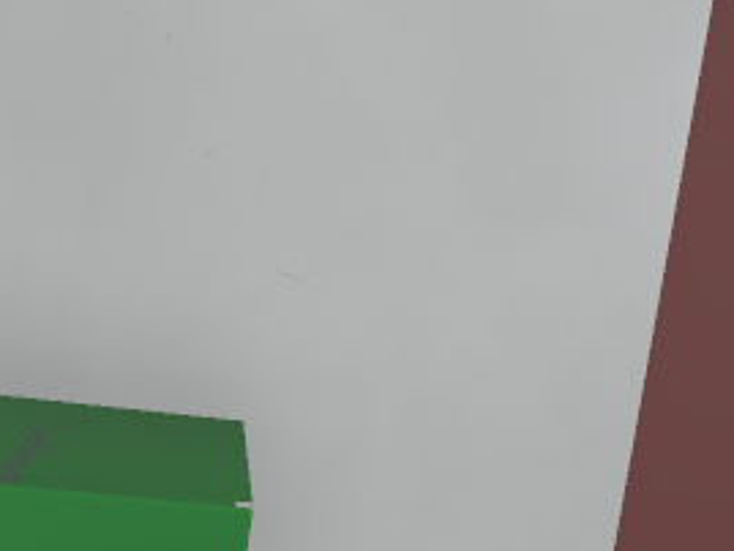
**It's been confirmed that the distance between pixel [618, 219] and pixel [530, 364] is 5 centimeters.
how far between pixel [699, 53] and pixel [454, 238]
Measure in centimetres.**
8.4 centimeters

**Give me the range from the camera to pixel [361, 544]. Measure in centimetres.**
24.5 centimeters

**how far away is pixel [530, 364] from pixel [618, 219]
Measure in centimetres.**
5 centimeters

